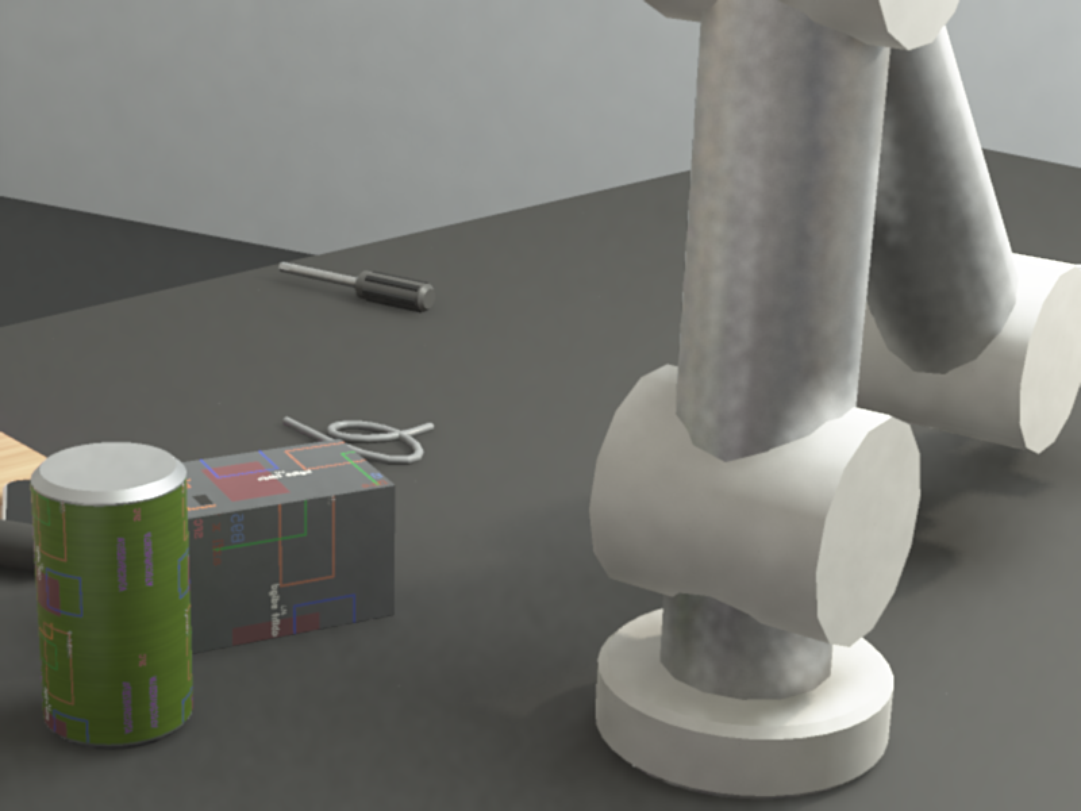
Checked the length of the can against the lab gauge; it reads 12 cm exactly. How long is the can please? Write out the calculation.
Actual size ≈ 12.0 cm (given)
Answer: 12.0 cm
